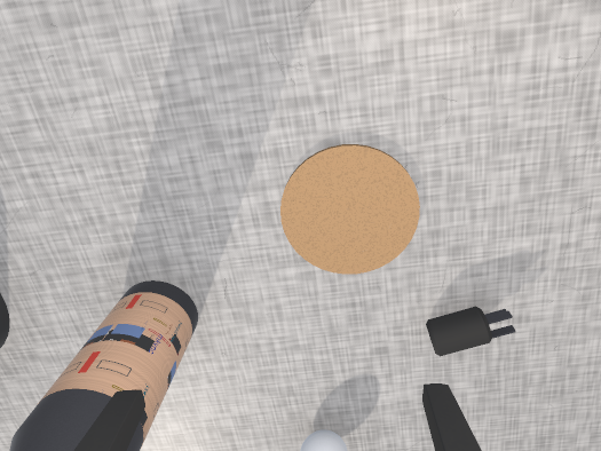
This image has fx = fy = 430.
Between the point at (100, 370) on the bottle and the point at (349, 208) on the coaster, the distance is 6.6 in.
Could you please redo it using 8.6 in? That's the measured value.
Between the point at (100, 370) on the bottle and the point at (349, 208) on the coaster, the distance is 8.6 in.
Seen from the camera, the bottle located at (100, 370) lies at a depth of 12 in.
